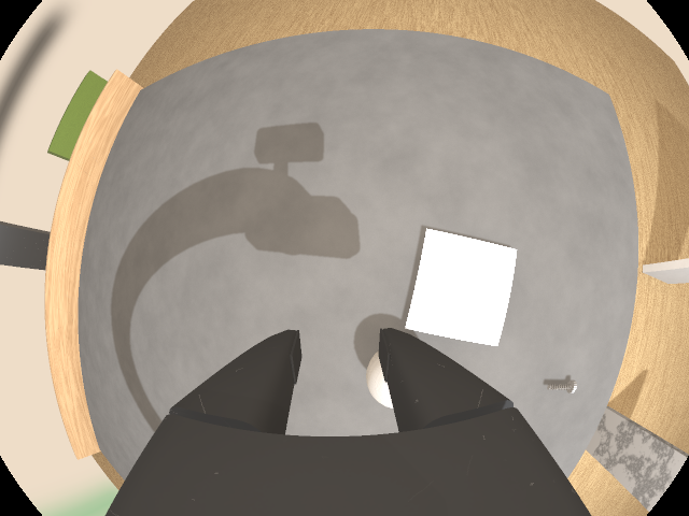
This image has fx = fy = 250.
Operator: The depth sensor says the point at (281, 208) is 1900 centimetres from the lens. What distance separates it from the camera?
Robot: That 1900 centimetres doesn't fit this picture. I'd estimate 25.2 centimetres.
